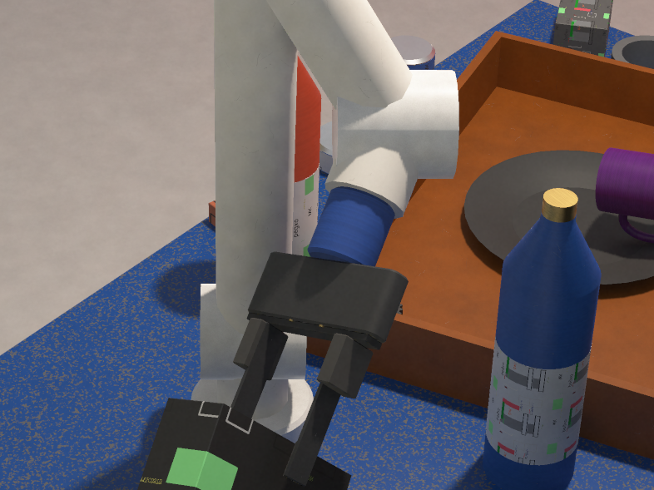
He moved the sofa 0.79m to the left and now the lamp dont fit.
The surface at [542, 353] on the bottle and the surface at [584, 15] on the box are 0.83m apart.
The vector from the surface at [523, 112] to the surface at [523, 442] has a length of 0.69m.
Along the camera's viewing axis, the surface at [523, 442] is 1.75m out.
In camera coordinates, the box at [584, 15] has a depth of 2.41m.
